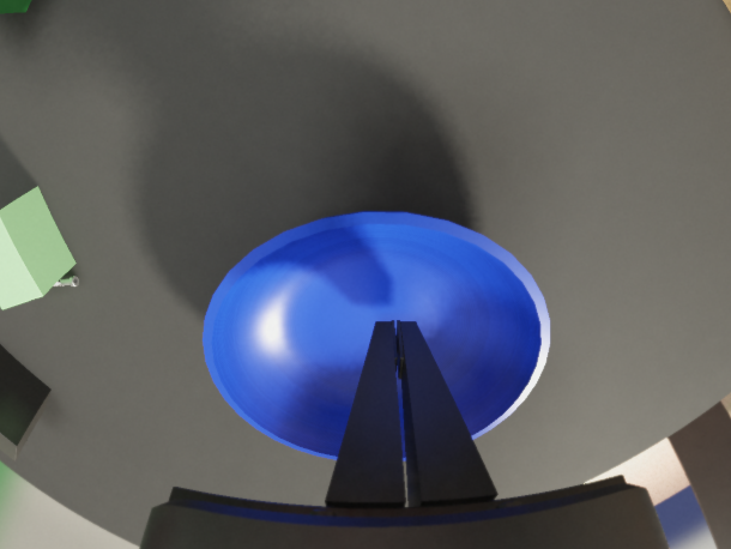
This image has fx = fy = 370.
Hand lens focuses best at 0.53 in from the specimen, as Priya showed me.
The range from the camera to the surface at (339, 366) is 5.6 in.
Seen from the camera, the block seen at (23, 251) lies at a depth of 3.7 in.
